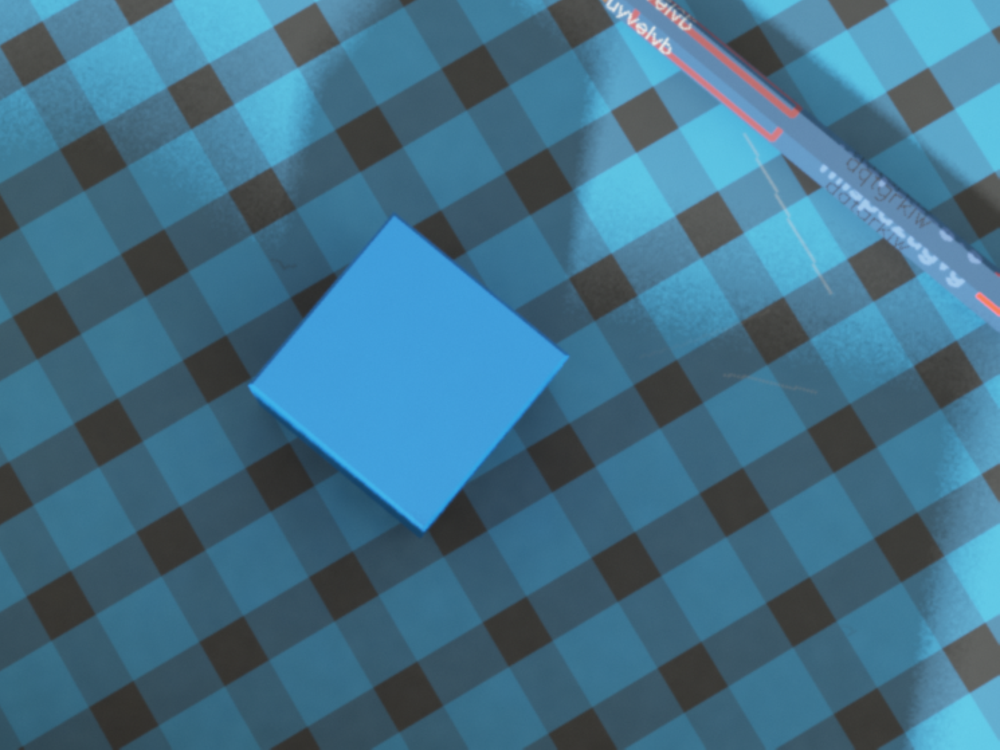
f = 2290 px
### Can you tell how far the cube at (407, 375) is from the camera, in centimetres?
roughly 39.9 cm

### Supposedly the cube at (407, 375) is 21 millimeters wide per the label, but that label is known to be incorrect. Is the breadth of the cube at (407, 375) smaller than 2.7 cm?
no

